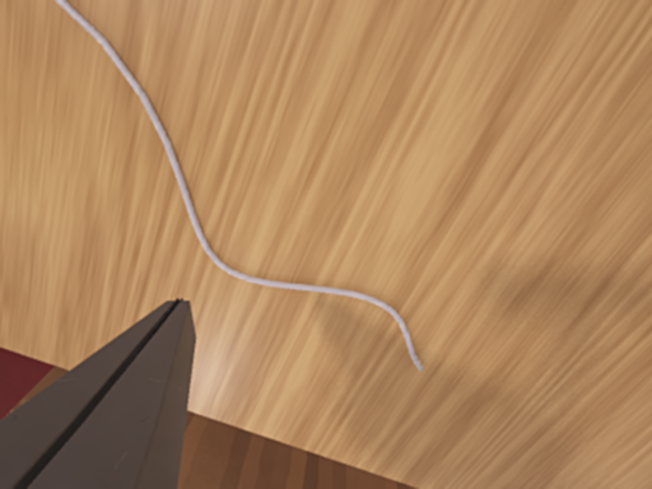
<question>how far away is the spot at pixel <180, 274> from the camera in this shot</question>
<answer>0.224 metres</answer>
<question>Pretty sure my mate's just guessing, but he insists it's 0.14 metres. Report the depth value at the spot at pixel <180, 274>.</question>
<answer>0.224 metres</answer>
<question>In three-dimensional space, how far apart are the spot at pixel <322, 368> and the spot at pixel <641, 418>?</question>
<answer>0.218 metres</answer>
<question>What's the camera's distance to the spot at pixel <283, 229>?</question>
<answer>0.209 metres</answer>
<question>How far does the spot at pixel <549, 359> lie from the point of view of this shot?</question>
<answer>0.236 metres</answer>
